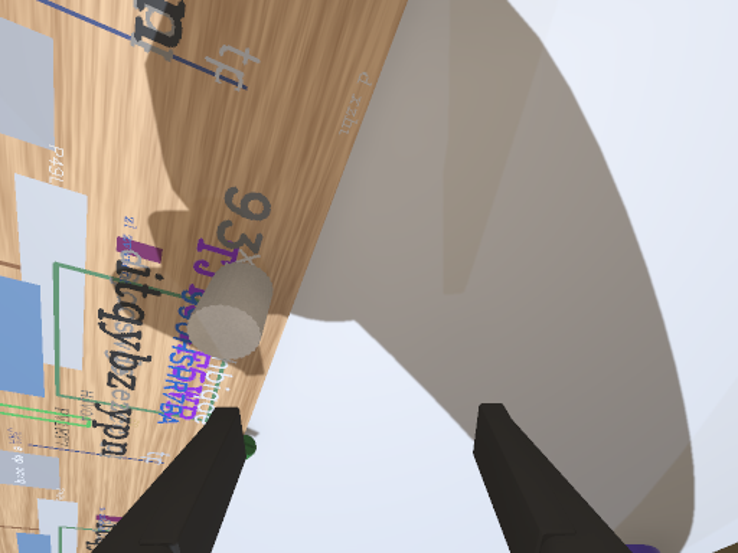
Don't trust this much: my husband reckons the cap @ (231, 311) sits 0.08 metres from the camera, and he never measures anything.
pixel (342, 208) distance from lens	0.108 metres
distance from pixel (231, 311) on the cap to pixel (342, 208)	0.044 metres
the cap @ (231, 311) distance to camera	0.093 metres
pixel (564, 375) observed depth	0.157 metres
